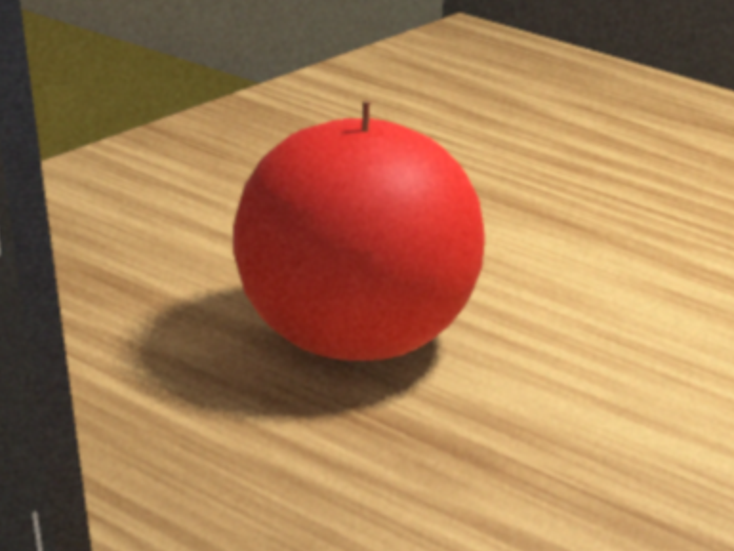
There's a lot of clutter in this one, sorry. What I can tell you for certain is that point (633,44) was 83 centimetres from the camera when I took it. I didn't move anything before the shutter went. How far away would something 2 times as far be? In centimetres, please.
166cm.
